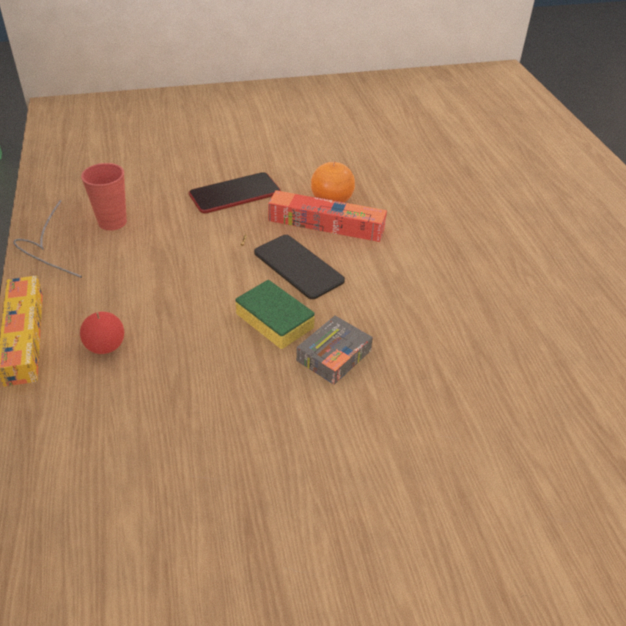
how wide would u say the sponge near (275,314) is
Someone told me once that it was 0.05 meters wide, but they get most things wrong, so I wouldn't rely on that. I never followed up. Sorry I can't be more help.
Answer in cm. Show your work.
Distance from the camera ≈ 101.2 cm
Edges: (259, 332), (289, 294)
Apparent size = √((289 − 259)² + (332 − 294)²) = 48 px
Focal length ≈ 700 px
Actual size = distance from the camera × apparent size ÷ focal length = 101.2 × 48 ÷ 700 = 6.9 cm
